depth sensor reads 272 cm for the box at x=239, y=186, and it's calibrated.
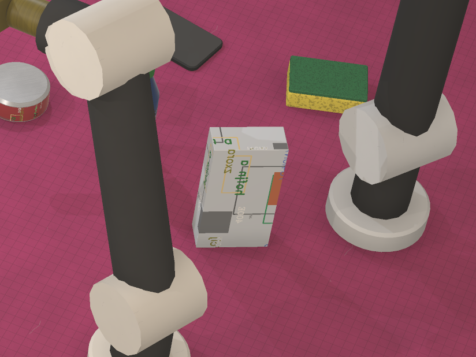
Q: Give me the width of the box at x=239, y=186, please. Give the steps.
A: Depth = 272.0 cm (given)
Edges: (200, 179), (278, 194)
Apparent span = √((278 - 200)² + (194 - 179)²) = 79 px
Focal length ≈ 2220 px
True span = depth × apparent span / focal length = 272.0 × 79 / 2220 = 9.7 cm
